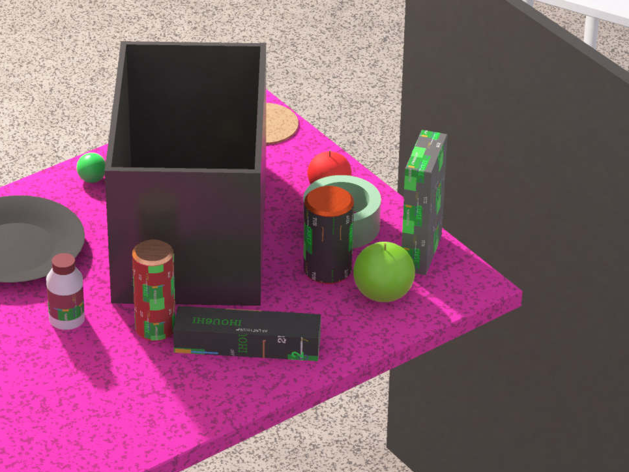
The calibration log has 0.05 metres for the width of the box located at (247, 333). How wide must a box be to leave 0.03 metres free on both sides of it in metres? 0.11 metres
